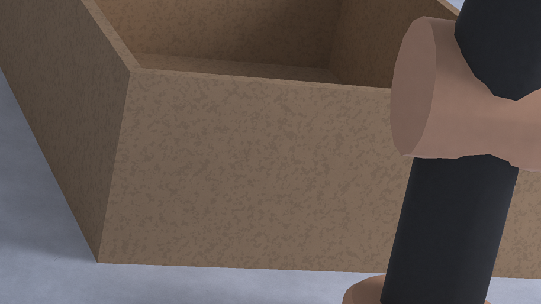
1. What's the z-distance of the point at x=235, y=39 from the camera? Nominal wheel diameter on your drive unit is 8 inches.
The point at x=235, y=39 sits 55 inches from the camera.
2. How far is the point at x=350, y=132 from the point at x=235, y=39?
The distance from the point at x=350, y=132 to the point at x=235, y=39 is 15.8 inches.
